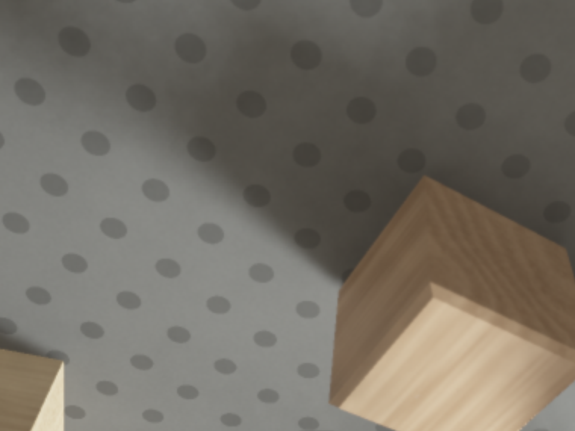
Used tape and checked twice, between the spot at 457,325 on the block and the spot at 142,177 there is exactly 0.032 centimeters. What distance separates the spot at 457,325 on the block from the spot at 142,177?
I think there's been a mix-up: it looks like 6.5 centimeters, not 0.032 centimeters.

